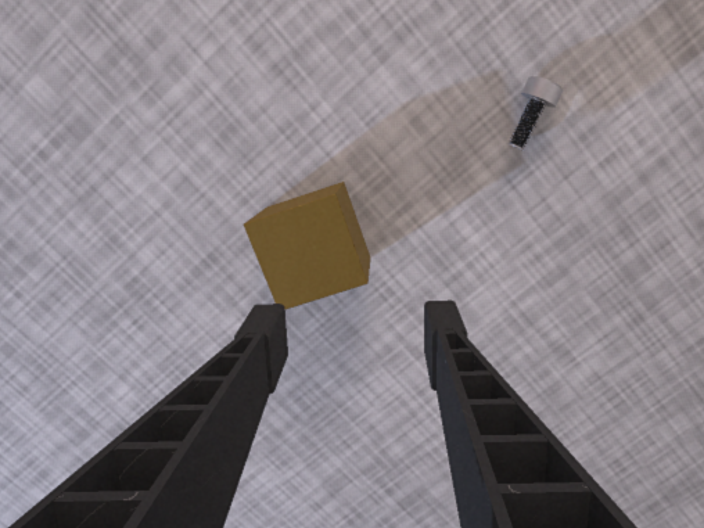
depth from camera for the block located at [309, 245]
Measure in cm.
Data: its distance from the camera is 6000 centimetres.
6000 centimetres can't be right. It looks like about 18.6 centimetres.
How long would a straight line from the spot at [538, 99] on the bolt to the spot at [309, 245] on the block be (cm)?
roughly 11 centimetres
